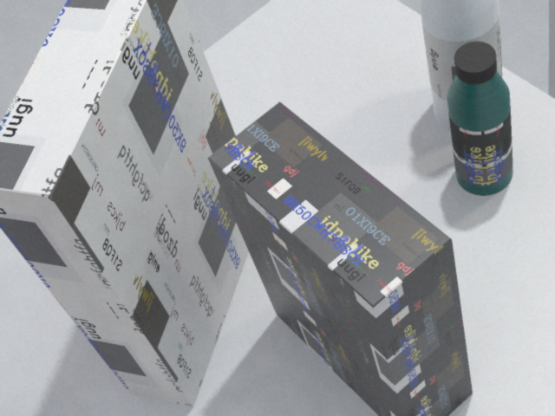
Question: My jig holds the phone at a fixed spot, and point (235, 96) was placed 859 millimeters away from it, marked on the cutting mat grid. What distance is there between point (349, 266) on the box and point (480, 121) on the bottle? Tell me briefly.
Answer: Straight-line distance, point (349, 266) on the box to point (480, 121) on the bottle: 209 millimeters.

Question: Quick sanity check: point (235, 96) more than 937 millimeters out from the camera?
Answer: Nope.

